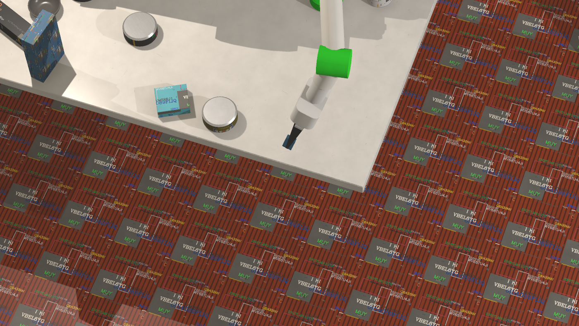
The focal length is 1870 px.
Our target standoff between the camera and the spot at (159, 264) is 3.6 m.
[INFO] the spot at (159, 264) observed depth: 4.98 m
